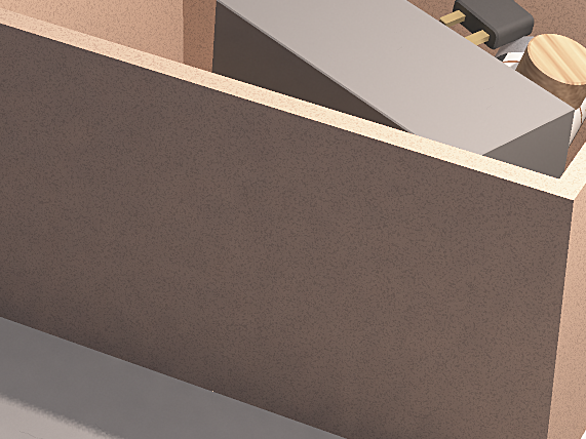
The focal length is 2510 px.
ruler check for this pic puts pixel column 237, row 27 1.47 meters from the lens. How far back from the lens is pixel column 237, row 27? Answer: 1.47 meters
